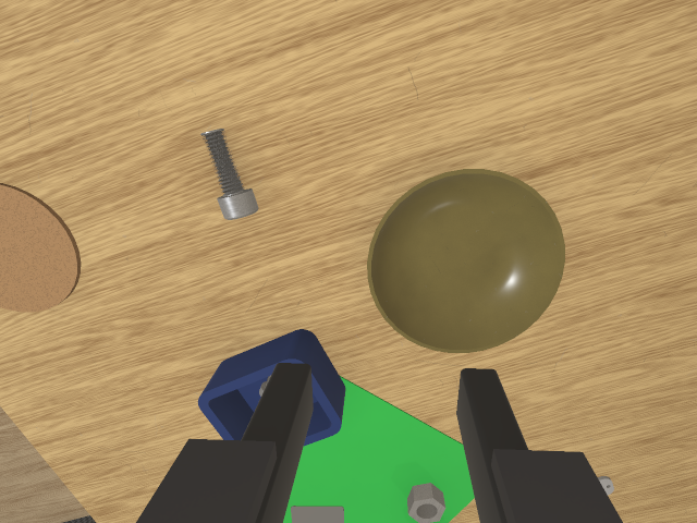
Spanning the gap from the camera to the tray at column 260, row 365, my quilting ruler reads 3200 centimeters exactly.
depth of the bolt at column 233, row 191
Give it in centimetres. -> 28.1 centimeters
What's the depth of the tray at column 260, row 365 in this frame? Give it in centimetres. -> I think there's been a mix-up: it looks like 30.6 centimeters, not 3200 centimeters.
